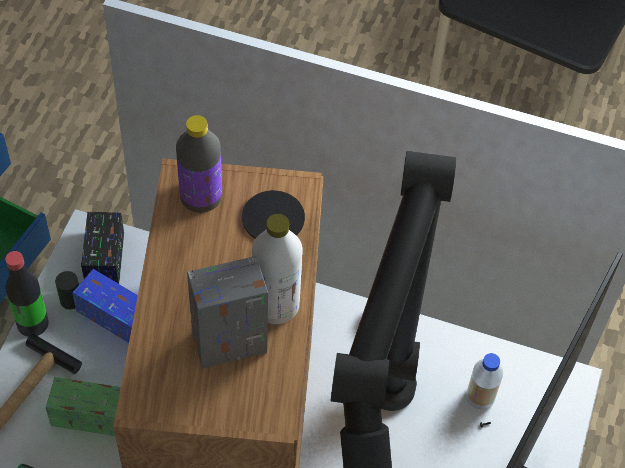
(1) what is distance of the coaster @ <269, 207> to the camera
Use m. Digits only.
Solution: 2.01
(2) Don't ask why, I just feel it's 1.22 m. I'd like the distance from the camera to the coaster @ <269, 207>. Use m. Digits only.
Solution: 2.01
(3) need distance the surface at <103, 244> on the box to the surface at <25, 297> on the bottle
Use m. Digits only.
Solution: 0.21
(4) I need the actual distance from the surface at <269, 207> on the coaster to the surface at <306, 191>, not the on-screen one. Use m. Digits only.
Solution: 0.07
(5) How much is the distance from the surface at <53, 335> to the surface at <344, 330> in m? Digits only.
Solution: 0.55
